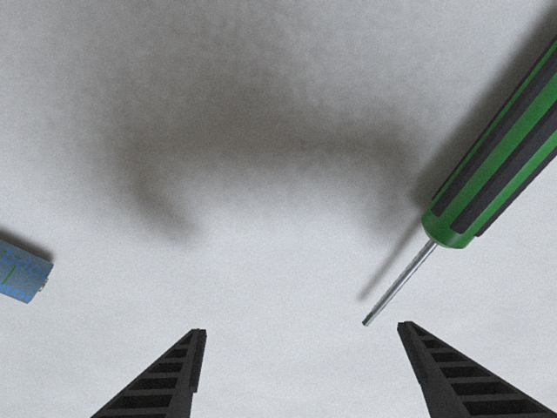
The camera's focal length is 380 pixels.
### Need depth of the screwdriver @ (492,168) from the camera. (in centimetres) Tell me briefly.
About 11.5 centimetres from the camera.

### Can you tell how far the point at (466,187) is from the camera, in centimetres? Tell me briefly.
About 12.2 centimetres.

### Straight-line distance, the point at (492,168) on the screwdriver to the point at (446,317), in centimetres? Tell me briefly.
It's about 10.5 centimetres.

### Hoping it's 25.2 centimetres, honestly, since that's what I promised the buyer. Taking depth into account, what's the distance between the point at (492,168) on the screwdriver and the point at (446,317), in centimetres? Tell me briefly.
Close to 10.5 centimetres.

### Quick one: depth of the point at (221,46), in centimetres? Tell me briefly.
10.8 centimetres or so.

